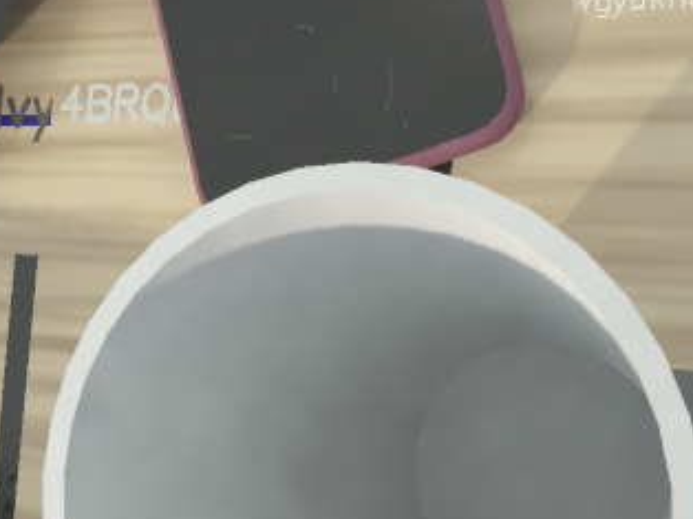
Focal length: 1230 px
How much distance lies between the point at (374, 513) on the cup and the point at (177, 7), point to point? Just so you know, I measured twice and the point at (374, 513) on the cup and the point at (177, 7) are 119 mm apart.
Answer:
119 mm
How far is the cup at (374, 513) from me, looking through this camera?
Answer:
225 mm
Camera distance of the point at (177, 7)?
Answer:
271 mm
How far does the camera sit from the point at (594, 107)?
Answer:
246 mm
